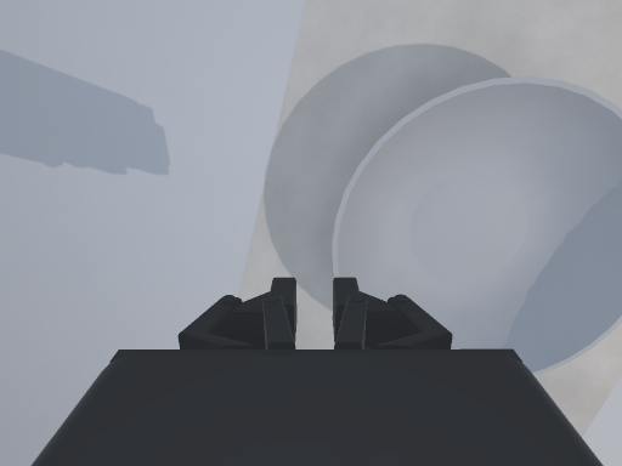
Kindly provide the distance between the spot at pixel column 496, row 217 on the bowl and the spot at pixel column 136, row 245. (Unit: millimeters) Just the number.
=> 245
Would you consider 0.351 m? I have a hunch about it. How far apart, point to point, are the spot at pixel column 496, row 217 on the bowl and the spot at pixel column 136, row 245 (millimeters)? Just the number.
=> 245
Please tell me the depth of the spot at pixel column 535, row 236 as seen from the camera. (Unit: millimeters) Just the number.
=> 242
